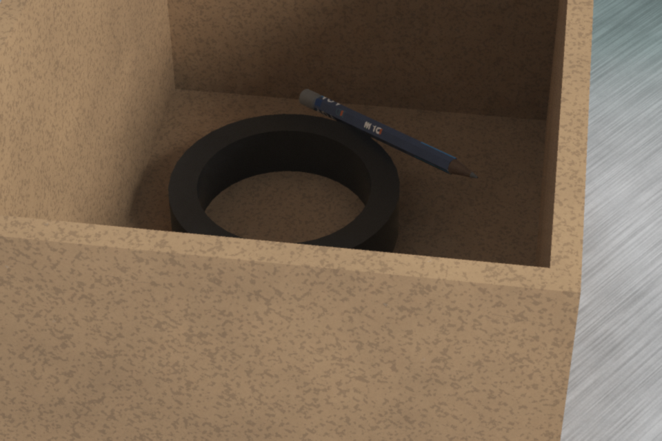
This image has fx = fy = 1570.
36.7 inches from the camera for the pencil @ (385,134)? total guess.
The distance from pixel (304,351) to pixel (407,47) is 12.1 inches.
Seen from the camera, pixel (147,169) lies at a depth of 28.7 inches.
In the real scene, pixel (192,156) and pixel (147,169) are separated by 1.6 inches, point to point.
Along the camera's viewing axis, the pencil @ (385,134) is 27.5 inches out.
